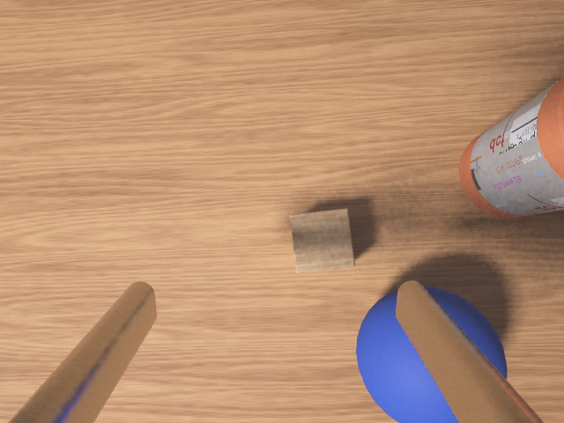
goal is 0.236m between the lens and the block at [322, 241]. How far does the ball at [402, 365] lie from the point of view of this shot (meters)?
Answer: Roughly 0.143 meters.
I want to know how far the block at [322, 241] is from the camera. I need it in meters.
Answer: Roughly 0.182 meters.
